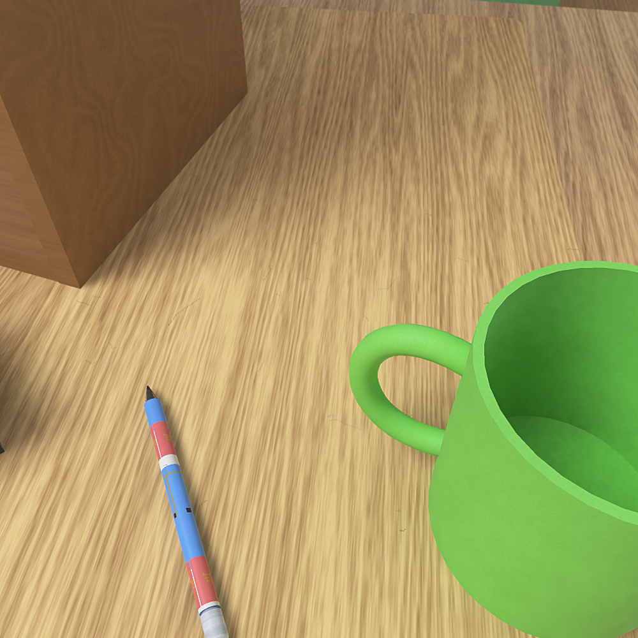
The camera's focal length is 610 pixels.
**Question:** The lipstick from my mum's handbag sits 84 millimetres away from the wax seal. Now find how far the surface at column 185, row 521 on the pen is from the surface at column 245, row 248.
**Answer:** ~151 millimetres

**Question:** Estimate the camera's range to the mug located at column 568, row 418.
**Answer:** ~244 millimetres

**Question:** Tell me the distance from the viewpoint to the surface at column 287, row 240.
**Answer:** ~325 millimetres

